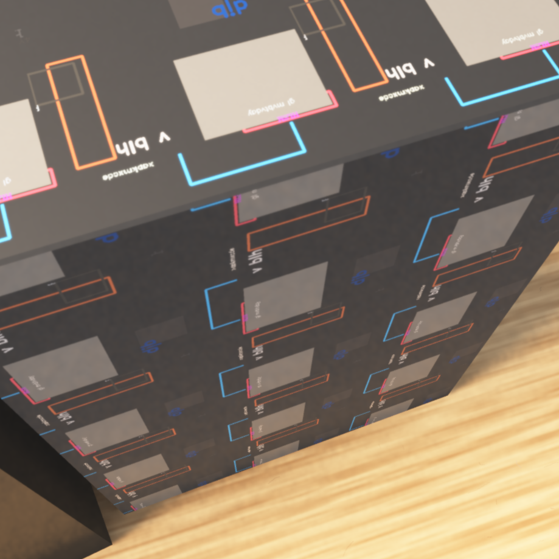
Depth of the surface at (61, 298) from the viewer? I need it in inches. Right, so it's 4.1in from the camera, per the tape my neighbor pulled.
4.1in

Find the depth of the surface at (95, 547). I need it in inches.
8.8in

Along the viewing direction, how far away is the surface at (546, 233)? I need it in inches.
6in

